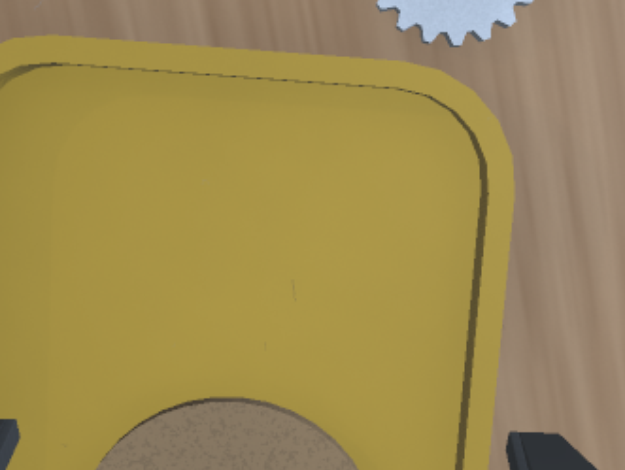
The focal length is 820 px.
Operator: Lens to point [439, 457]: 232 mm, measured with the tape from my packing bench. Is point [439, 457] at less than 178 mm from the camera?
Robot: Nope.
